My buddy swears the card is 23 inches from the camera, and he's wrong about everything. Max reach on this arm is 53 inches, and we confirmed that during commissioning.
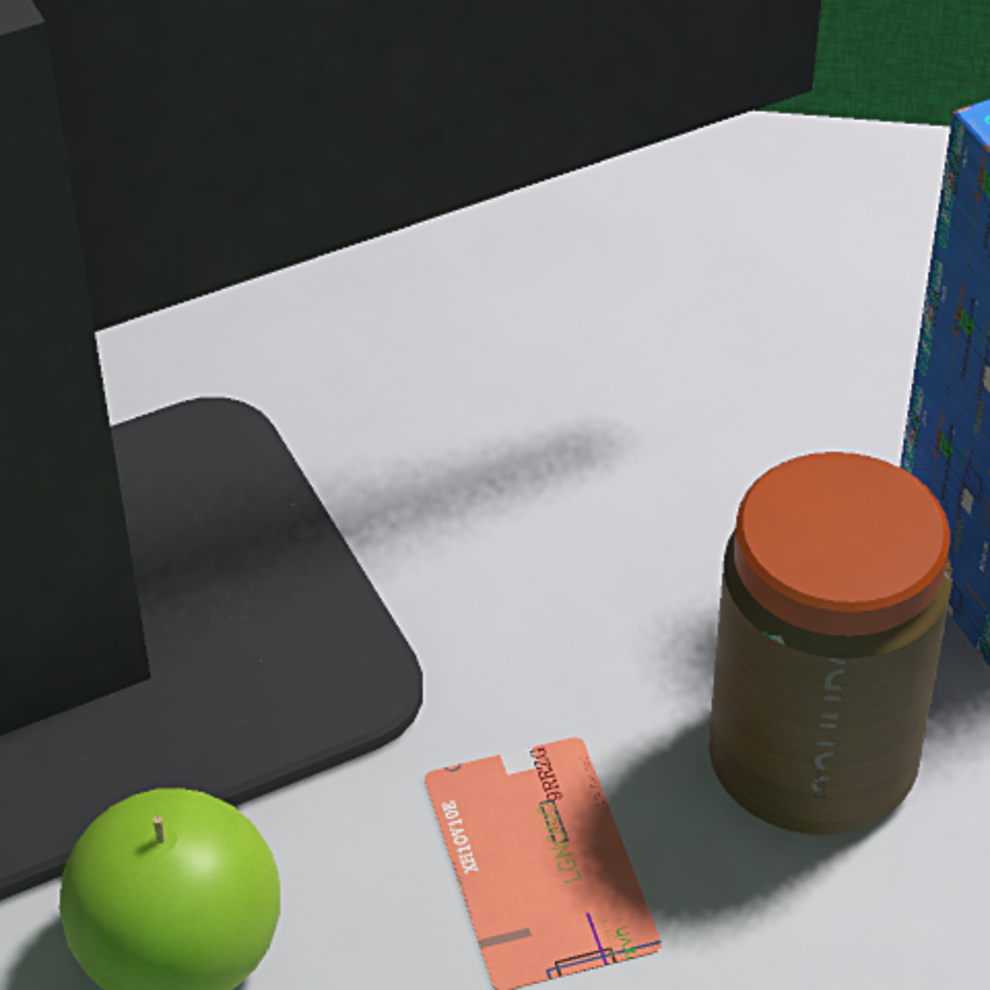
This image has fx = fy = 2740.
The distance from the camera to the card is 34 inches.
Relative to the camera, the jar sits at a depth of 32 inches.
